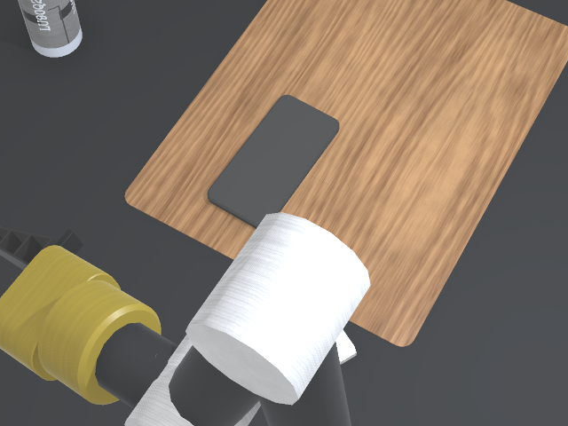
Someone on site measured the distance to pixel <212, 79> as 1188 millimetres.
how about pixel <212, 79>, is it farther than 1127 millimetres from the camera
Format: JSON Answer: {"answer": true}
